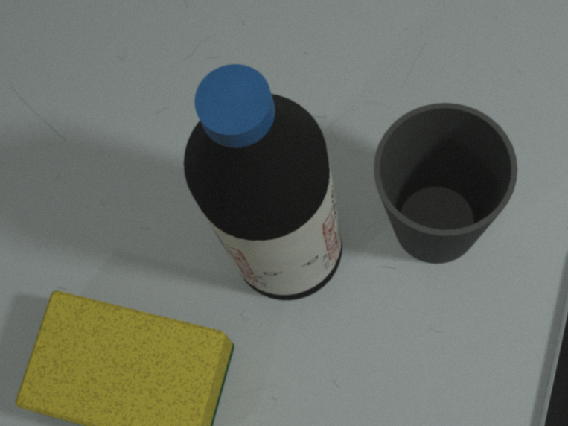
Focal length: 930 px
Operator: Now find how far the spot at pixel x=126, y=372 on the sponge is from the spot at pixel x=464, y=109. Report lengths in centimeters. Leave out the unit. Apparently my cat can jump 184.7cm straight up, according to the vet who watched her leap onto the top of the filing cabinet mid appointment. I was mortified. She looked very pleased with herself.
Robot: 22.8
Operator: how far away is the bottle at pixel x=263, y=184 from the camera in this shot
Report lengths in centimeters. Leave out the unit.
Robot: 39.3
